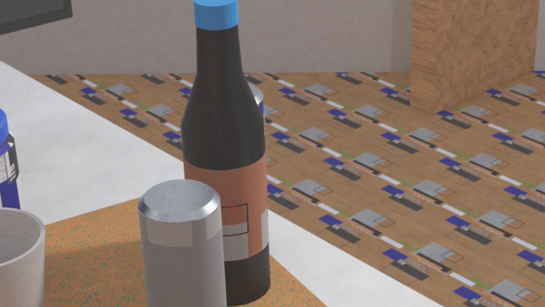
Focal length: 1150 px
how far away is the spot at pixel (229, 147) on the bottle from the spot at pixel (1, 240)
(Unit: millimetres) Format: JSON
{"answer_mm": 179}
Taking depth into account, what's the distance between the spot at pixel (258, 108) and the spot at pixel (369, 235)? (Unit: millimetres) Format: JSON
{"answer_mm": 1946}
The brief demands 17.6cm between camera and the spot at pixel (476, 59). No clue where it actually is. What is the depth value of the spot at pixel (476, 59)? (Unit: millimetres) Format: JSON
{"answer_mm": 3360}
